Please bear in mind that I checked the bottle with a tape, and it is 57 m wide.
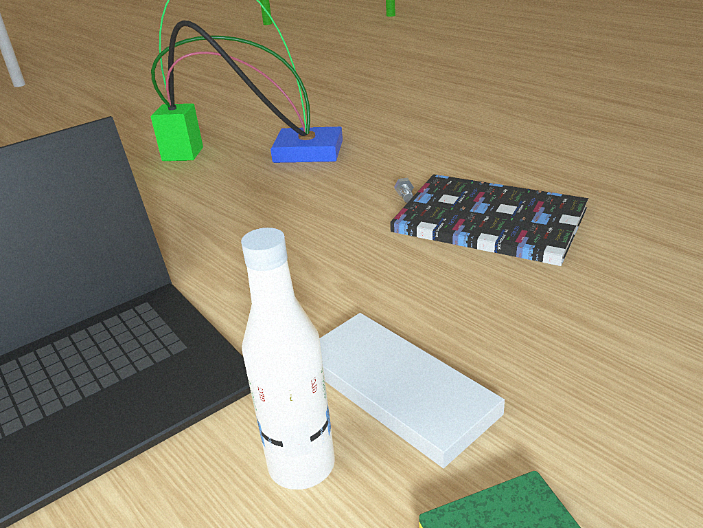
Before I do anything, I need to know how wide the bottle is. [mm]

I think there's been a mix-up: it looks like 57mm, not 57 m.

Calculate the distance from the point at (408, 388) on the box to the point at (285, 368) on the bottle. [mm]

174mm

